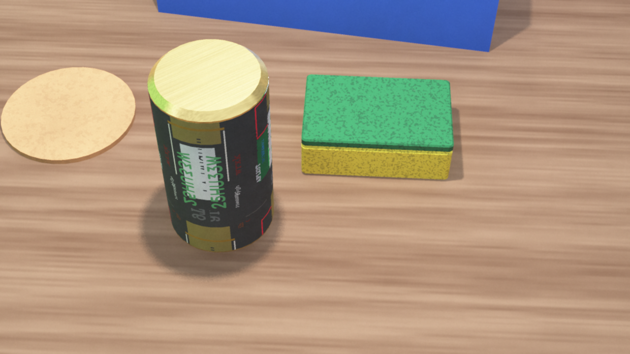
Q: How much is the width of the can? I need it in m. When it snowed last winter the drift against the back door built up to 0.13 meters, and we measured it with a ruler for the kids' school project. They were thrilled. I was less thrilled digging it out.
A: 0.06
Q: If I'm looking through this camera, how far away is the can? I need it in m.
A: 0.5
